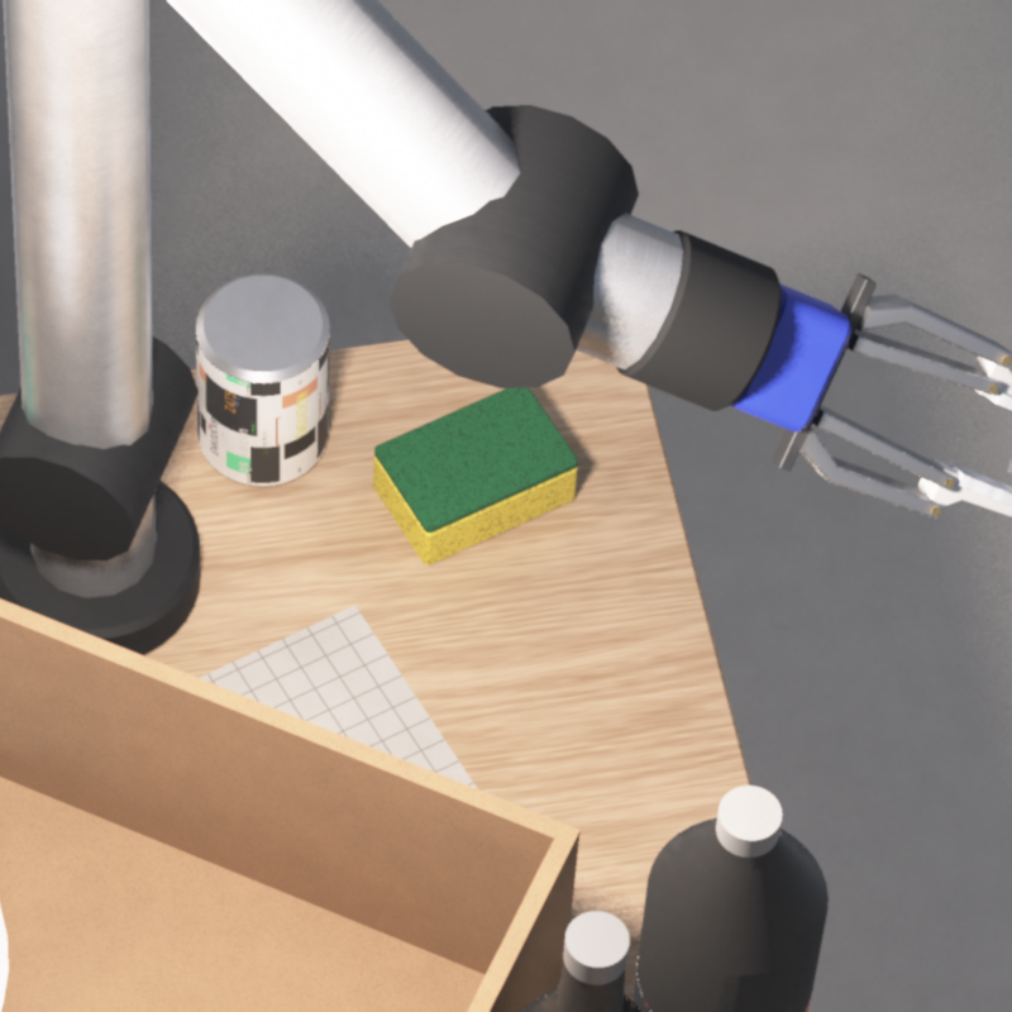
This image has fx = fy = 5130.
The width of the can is 0.07 m.
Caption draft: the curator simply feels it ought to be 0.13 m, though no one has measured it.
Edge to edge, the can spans 0.07 m.
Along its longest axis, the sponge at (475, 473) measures 0.1 m.
